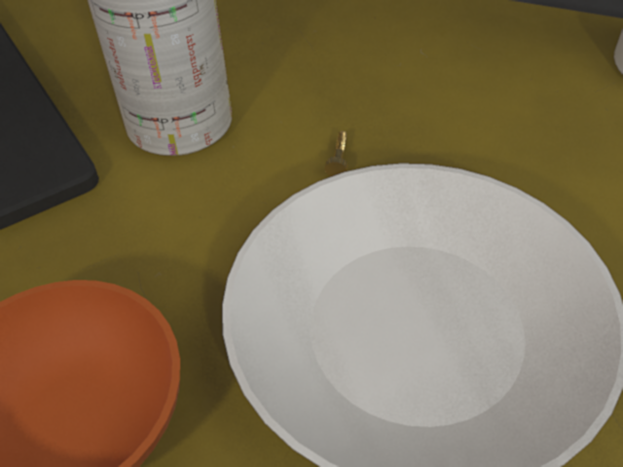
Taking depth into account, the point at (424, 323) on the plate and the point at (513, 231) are 0.063 m apart.
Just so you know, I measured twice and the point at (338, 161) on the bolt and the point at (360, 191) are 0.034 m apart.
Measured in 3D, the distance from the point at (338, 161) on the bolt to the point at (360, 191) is 0.034 m.
